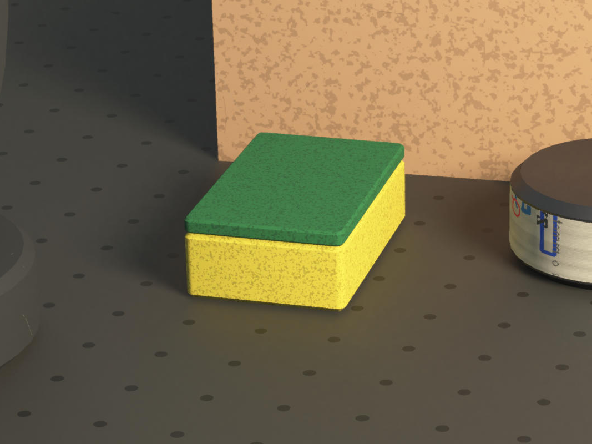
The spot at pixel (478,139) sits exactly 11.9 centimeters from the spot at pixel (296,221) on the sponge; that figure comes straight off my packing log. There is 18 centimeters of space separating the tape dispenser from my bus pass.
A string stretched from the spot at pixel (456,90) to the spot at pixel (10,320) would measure 20.2 centimeters.
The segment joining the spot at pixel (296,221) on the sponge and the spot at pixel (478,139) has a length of 11.9 centimeters.
